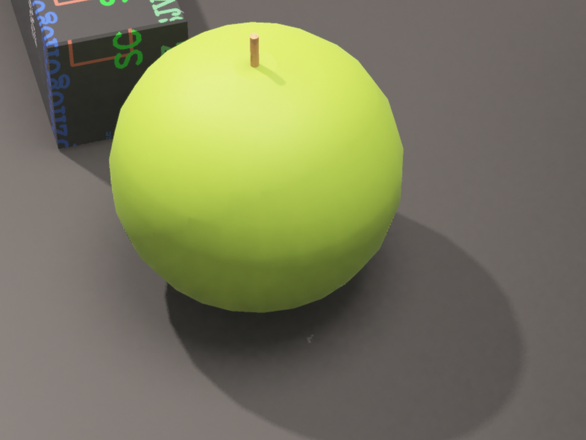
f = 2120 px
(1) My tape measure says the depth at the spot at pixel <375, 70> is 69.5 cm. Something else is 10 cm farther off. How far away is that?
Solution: That comes to 79.5 cm.
